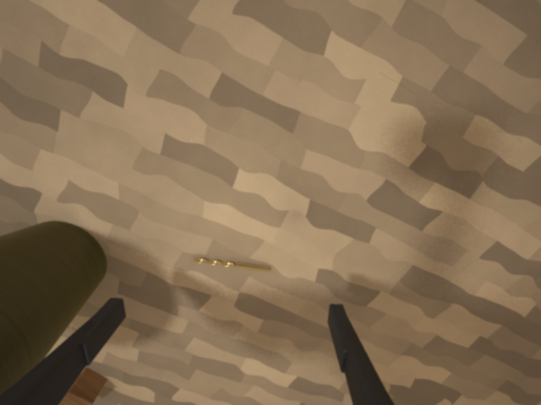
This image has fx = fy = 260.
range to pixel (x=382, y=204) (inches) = 6.3
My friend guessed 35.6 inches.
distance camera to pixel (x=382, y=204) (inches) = 6.3
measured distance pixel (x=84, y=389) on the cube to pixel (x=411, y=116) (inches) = 11.7
